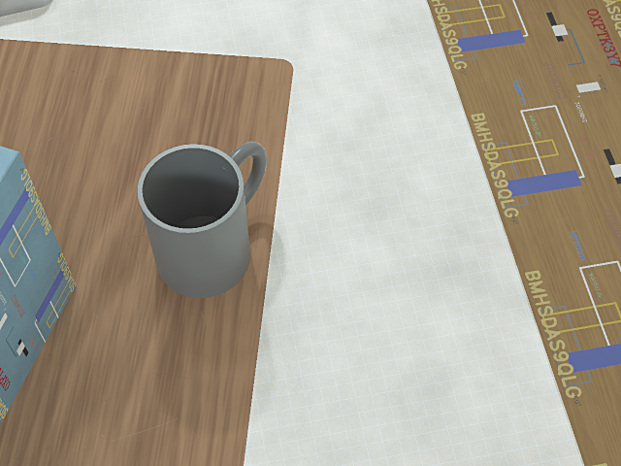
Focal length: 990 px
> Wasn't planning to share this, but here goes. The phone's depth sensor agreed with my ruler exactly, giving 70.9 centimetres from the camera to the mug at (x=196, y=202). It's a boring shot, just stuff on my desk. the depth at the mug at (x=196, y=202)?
70.9 centimetres
